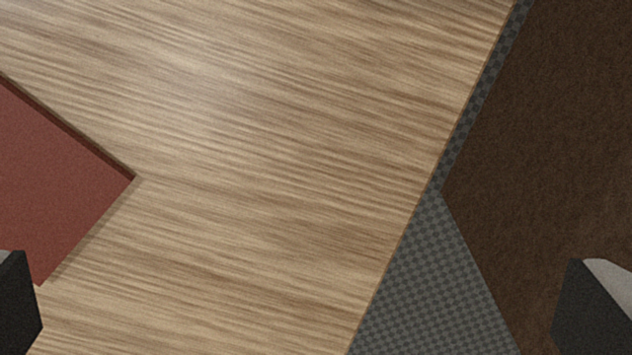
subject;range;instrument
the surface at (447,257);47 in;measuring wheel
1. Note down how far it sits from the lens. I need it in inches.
47 in
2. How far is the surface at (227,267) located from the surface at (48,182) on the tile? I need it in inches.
3.6 in
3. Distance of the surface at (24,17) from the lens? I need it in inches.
8.7 in
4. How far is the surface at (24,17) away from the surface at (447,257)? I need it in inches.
42.7 in
